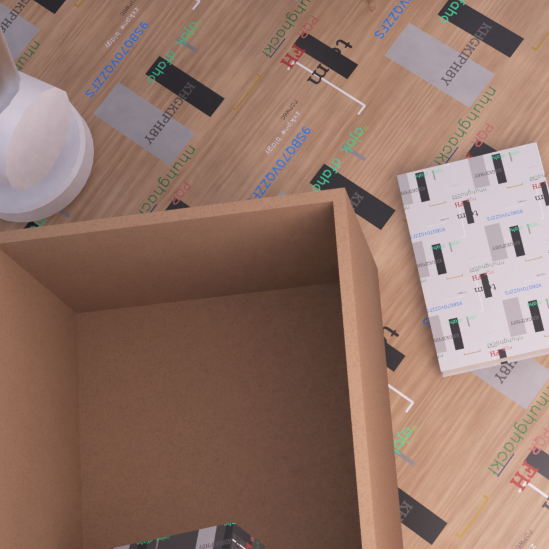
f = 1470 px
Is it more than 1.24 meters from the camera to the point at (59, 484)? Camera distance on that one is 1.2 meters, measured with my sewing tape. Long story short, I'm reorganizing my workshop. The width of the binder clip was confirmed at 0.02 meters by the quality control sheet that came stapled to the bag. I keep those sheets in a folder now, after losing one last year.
No.
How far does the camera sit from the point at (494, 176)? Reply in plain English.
The scene depth at the point at (494, 176) is 1.25 meters.
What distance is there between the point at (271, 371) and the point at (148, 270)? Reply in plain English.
Measured in 3D, the distance from the point at (271, 371) to the point at (148, 270) is 0.14 meters.
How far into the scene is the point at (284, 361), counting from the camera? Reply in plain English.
Seen from the camera, the point at (284, 361) lies at a depth of 1.26 meters.
